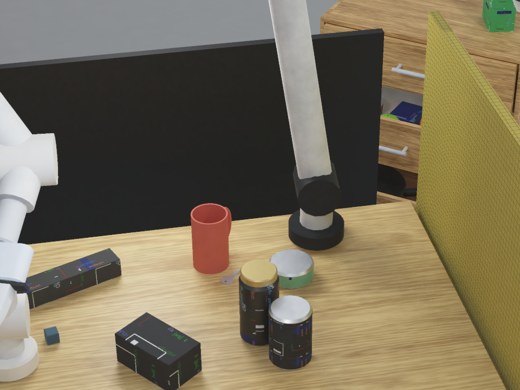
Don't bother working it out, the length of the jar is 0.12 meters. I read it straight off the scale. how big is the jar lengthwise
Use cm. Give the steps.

Physical size ~ 12.0 cm (as stated)
There's nothing to calculate: the length is 12.0 cm.
